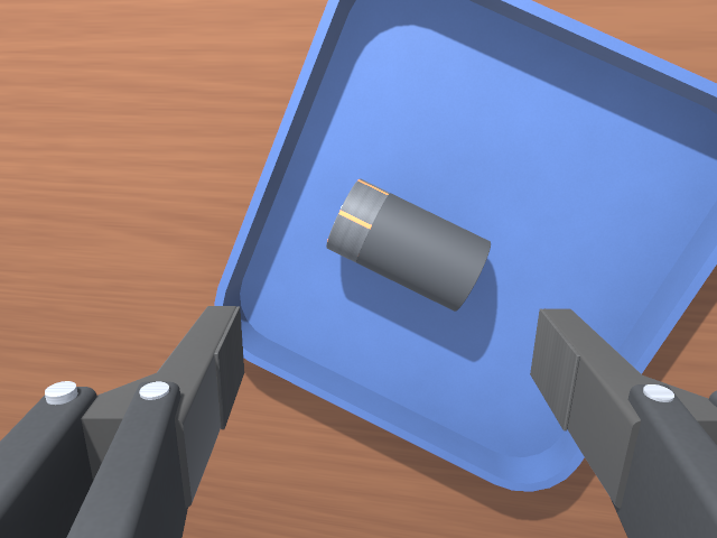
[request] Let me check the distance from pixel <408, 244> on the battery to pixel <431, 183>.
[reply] 4 cm
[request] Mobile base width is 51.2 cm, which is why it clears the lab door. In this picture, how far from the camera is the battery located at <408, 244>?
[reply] 21.1 cm
